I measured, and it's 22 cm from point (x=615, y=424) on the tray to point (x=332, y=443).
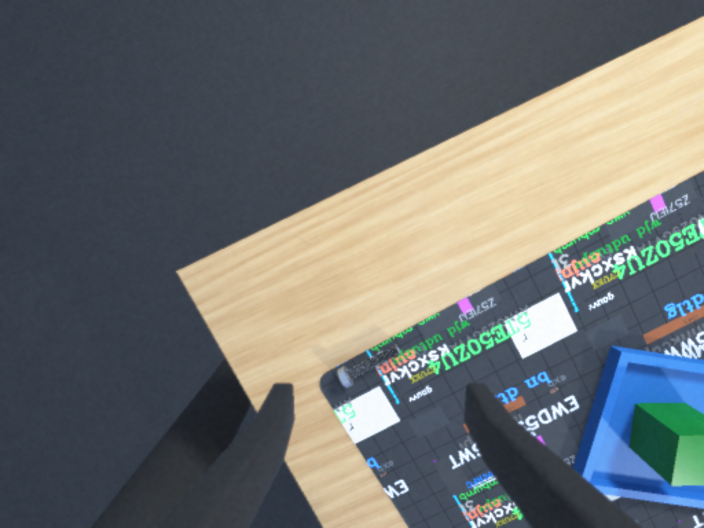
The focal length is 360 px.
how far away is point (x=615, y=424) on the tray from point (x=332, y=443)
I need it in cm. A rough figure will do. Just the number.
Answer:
22
